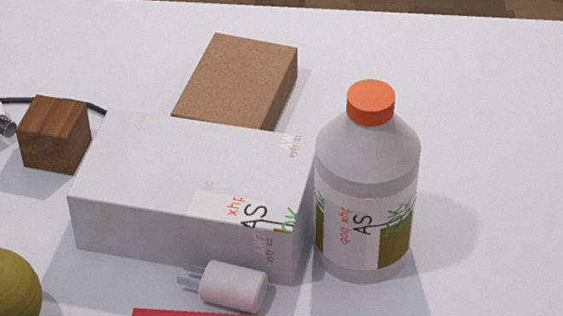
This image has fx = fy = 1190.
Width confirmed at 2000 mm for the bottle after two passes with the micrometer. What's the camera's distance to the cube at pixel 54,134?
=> 875 mm
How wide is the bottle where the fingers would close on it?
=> Roughly 65 mm. The 2000 mm figure must have the wrong number or unit.
